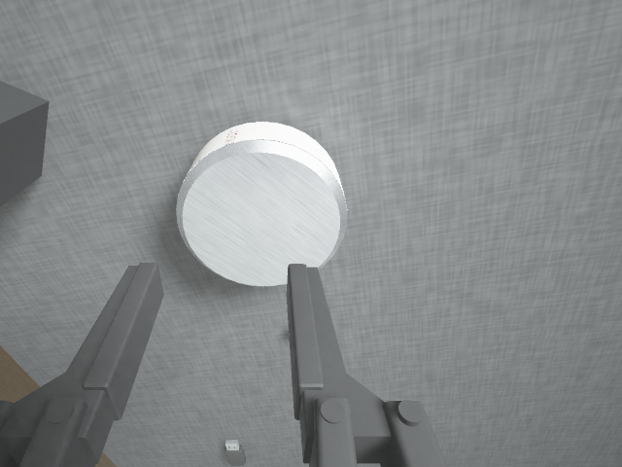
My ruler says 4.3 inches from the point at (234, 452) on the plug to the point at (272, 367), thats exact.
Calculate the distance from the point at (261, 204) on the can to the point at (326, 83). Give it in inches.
2.1 inches
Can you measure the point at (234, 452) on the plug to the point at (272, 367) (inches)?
4.3 inches
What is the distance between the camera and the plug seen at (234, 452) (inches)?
11.4 inches
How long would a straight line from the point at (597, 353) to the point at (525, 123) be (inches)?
6.8 inches
